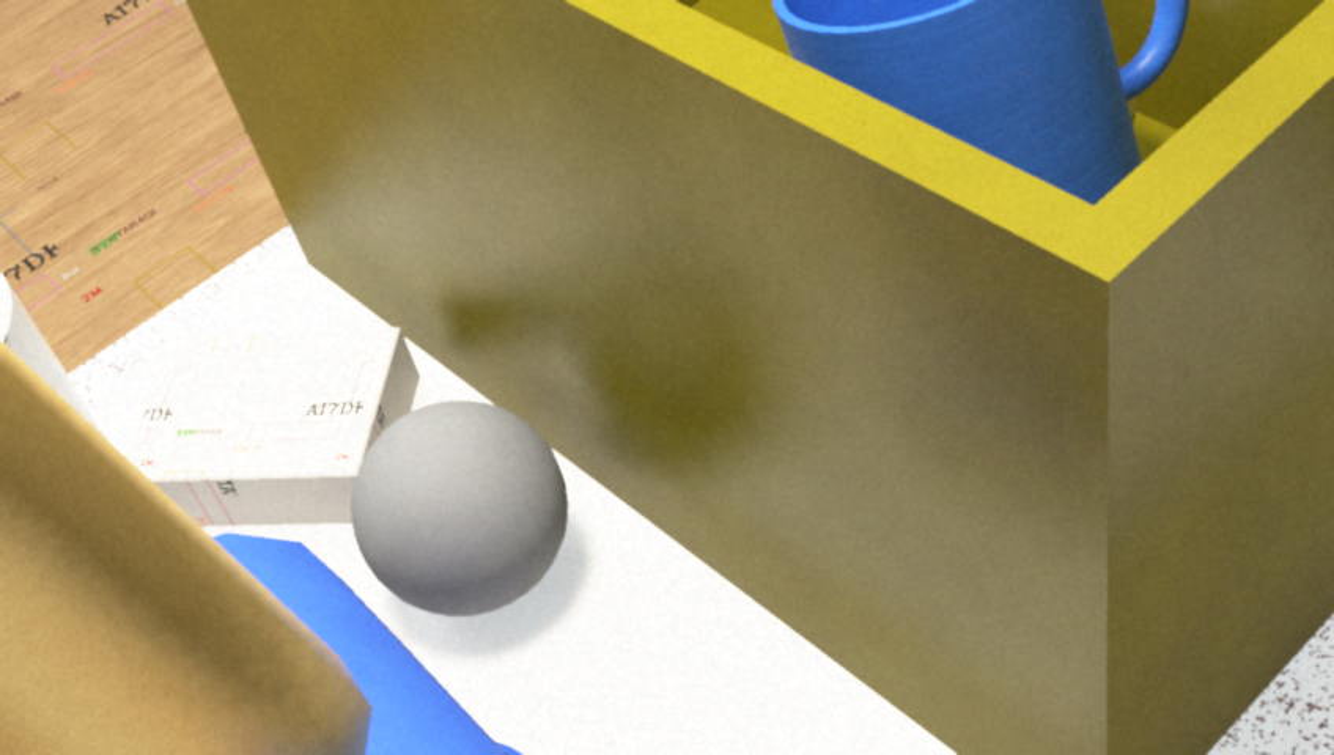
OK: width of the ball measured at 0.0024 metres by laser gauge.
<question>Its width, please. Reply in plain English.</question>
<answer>Roughly 0.064 metres. The 0.0024 metres figure must have the wrong number or unit.</answer>
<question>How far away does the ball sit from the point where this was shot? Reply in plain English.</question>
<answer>Roughly 0.508 metres.</answer>
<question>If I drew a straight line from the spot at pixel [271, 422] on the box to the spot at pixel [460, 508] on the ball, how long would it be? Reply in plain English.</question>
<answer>Around 0.113 metres.</answer>
